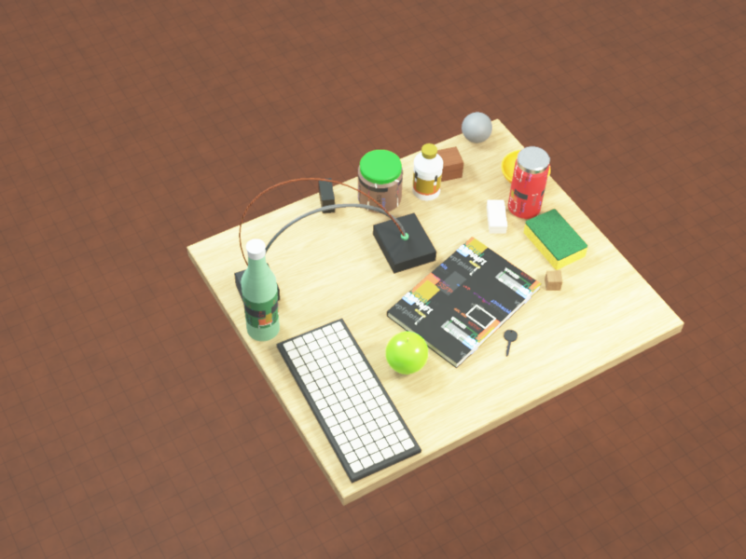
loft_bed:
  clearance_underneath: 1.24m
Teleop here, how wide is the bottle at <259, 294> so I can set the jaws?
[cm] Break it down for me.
Distance from the camera ≈ 194.0 cm
Edges: (243, 291), (276, 289)
Size in the image = √((276 − 243)² + (291 − 289)²) = 33 px
Focal length ≈ 1150 px
Actual size = distance from the camera × size in the image ÷ focal length = 194.0 × 33 ÷ 1150 = 5.6 cm
